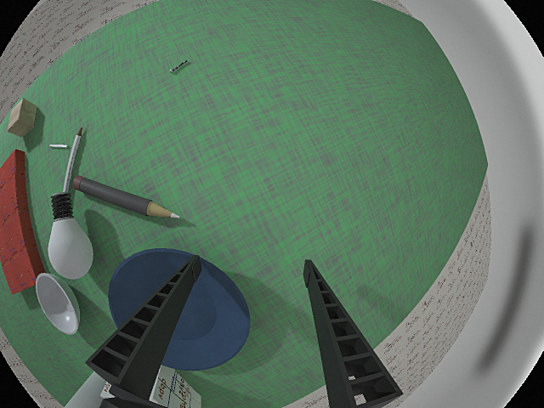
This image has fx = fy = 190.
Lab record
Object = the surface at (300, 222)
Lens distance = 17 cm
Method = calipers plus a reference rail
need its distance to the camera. The camera is 17 cm from the surface at (300, 222).
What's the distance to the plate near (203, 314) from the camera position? 14.3 cm.
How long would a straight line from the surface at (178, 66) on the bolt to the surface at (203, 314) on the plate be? Straight line: 23.3 cm.
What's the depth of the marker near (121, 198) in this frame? The depth is 11.8 cm.
